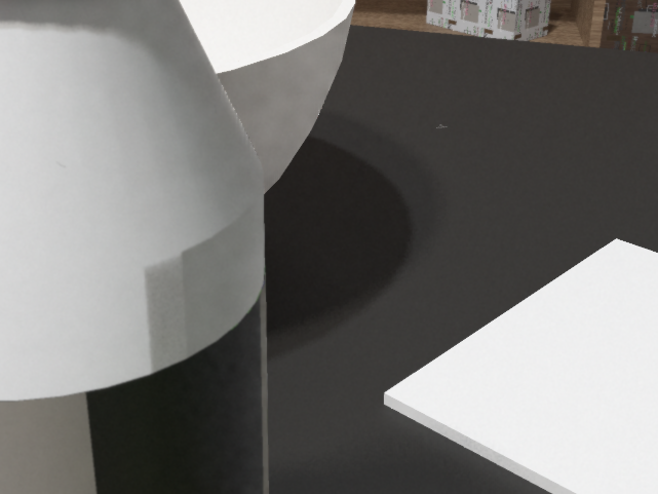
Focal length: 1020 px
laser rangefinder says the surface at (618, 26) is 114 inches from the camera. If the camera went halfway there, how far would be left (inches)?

57 inches.

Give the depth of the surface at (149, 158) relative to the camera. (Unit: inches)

3.2 inches.

